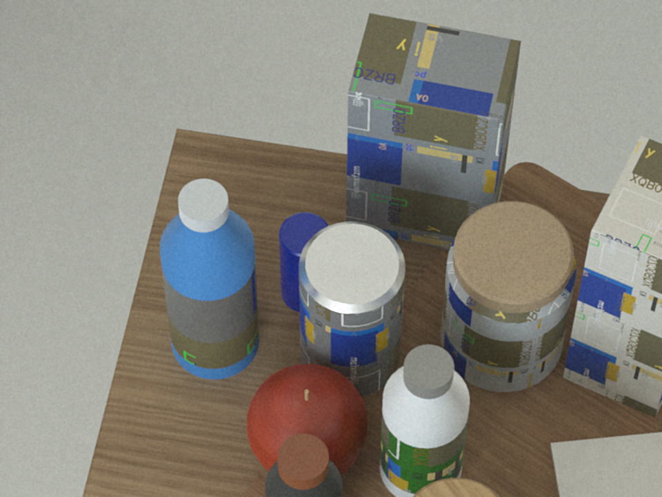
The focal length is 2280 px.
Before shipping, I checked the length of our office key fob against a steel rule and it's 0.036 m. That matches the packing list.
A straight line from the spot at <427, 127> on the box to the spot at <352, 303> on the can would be 0.13 m long.
